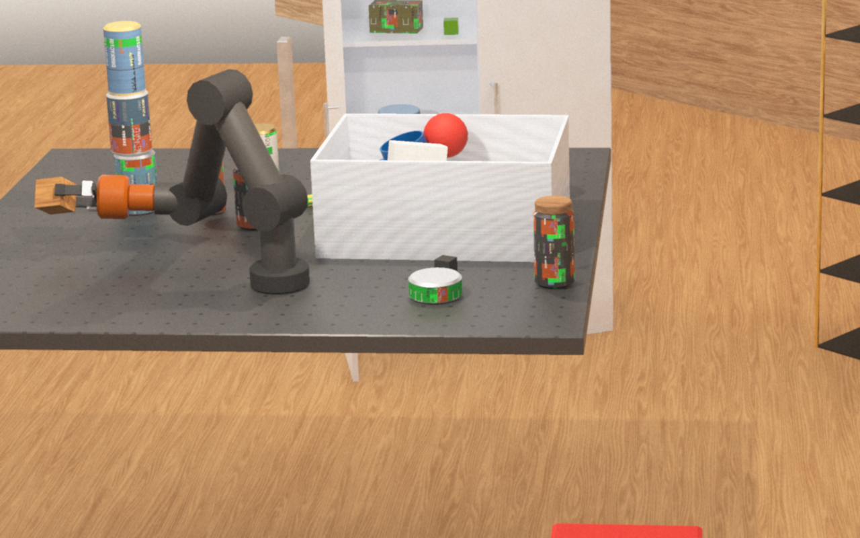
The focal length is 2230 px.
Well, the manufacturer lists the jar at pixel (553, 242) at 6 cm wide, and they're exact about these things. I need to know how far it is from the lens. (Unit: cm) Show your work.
True span: about 6.0 cm, as given
Opposite edges: (534, 242), (574, 242)
Span in pixels = 574 - 534 = 40 px
Distance from the camera = focal length * true span / span in pixels = 2230 * 6.0 / 40 = 334.5 cm
